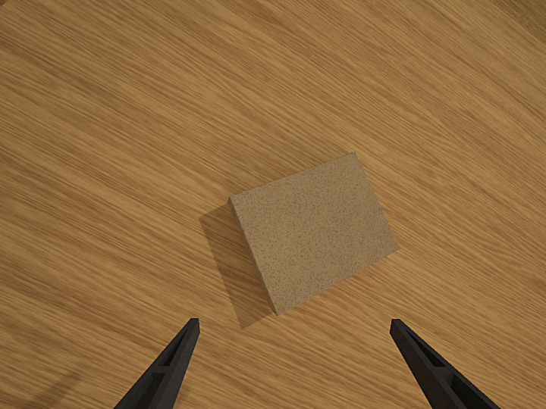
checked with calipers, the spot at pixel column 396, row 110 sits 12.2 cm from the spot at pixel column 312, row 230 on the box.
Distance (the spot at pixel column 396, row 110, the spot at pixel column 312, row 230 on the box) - 12.2 cm
